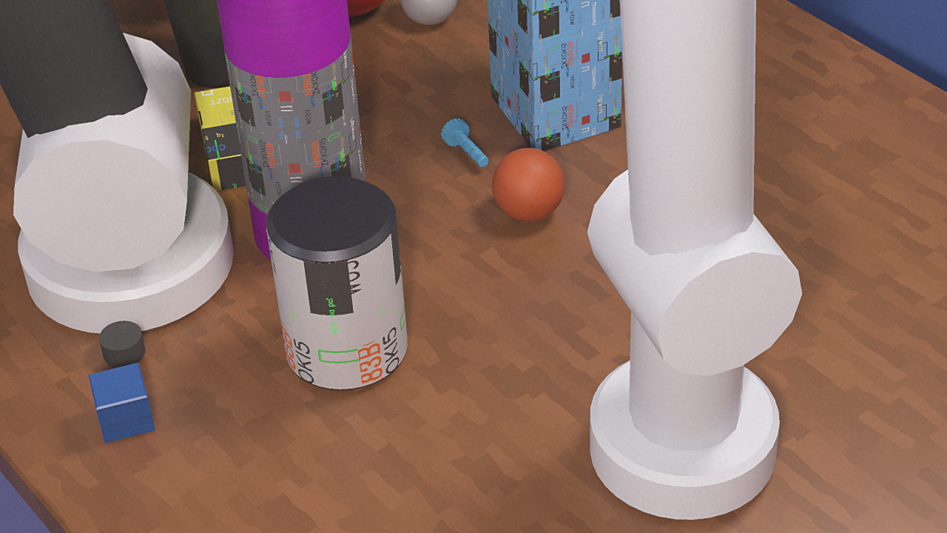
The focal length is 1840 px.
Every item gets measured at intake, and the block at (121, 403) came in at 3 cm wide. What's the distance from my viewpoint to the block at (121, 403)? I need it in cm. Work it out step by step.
True size = 3.0 cm (from the question)
Opposite edges: (96, 408), (146, 396)
Apparent size = sqrt((146 - 96)^2 + (408 - 396)^2) = 51 px
Distance = focal length * true size / apparent size = 1840 * 3.0 / 51 = 108.2 cm
